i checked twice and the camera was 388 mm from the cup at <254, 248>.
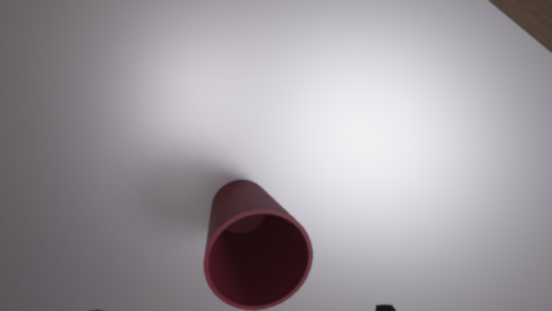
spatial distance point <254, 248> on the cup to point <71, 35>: 239 mm
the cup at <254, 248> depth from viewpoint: 388 mm
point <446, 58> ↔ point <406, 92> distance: 52 mm
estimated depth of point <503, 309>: 516 mm
